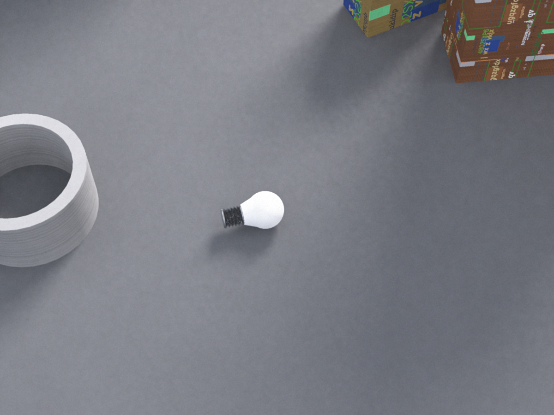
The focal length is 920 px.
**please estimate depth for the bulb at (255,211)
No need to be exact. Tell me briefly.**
The depth of the bulb at (255,211) is 62cm.

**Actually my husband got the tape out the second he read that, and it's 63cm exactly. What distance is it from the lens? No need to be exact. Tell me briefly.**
Seen from the camera, the bulb at (255,211) lies at a depth of 63cm.

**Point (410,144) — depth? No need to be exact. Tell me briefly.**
The range from the camera to point (410,144) is 69cm.

